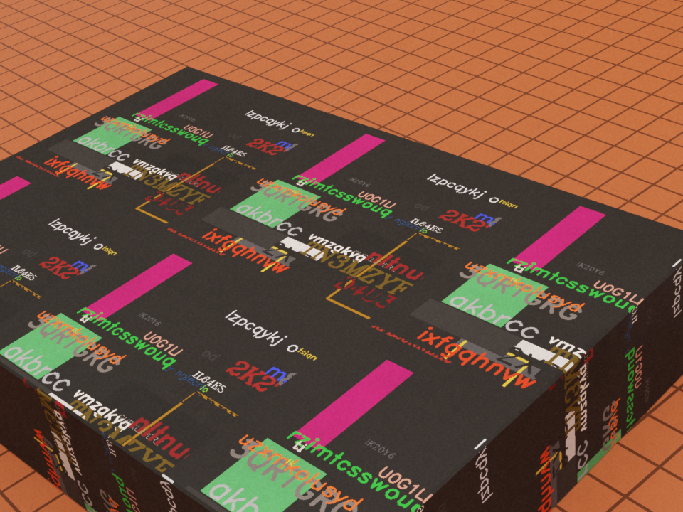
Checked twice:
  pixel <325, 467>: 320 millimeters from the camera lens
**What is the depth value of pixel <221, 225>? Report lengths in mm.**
Depth: 433 millimeters.

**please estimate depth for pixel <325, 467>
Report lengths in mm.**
It's 320 millimeters, as stated.

